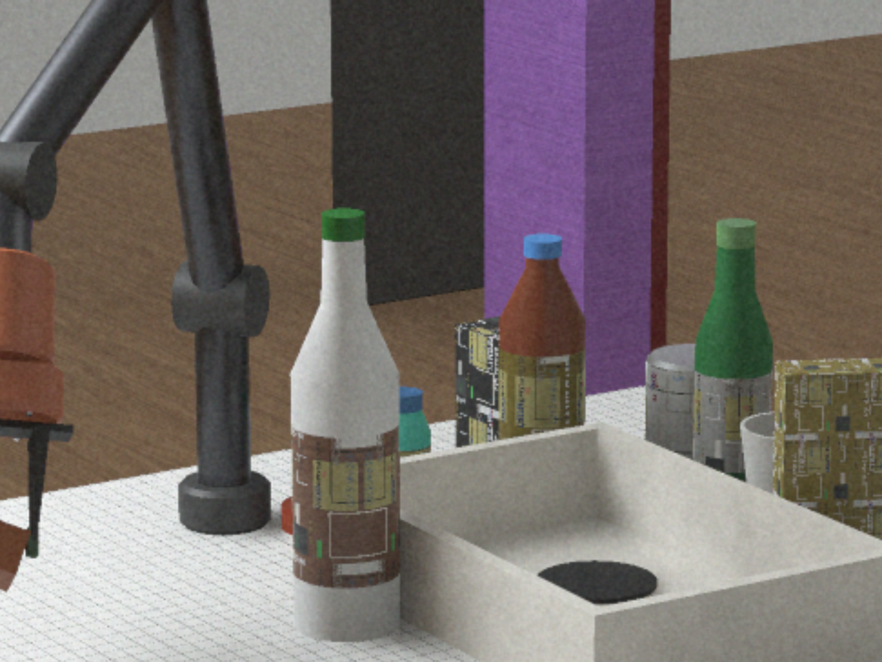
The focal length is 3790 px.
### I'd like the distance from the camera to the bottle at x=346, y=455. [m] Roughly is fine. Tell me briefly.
Looks like 2.6 meters.

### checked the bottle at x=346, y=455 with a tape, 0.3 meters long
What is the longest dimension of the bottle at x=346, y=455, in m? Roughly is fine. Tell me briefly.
You said it's 0.3 meters.

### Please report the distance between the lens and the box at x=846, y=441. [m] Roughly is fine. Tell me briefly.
It's 2.7 meters away.

